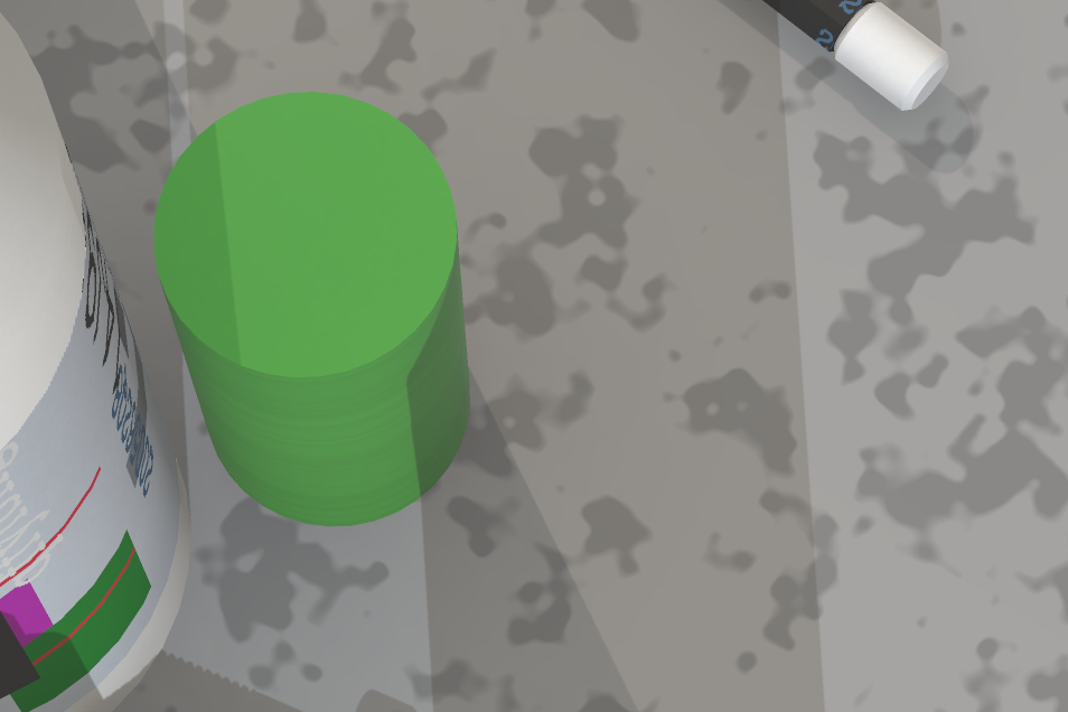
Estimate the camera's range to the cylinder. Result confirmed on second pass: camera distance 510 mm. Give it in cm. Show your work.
Depth = 51.0 cm, as given
Answer: 51.0 cm
